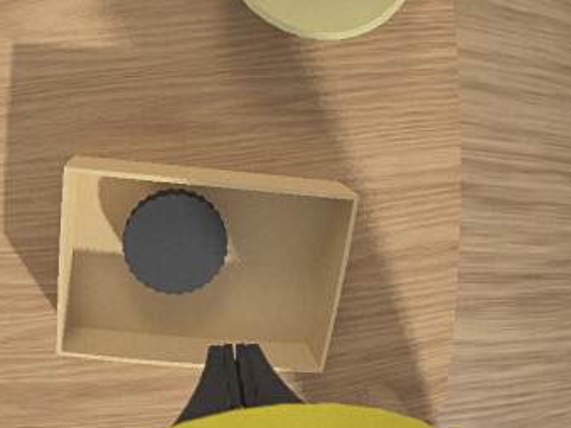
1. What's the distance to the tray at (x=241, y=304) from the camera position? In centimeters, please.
26.4 cm.
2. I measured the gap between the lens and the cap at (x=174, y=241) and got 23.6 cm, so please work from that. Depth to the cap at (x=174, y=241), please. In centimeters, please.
23.6 cm.
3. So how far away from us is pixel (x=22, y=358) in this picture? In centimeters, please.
25.1 cm.
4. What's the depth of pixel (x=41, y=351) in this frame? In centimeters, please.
25.2 cm.
